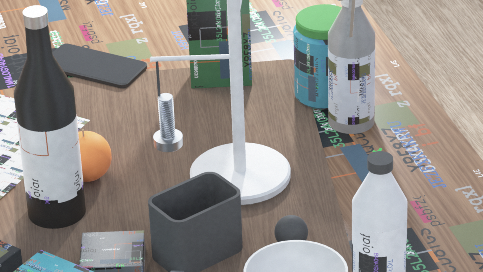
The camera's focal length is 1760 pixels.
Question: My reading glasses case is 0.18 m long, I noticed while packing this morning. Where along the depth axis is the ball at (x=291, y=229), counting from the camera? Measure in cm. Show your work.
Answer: Physical size ≈ 4.1 cm
Opposite edges: (274, 229), (307, 227)
Apparent size = √((307 - 274)² + (229 - 227)²) = 33 px
Depth = focal length × physical size / apparent size = 1760 × 4.1 / 33 = 218.7 cm
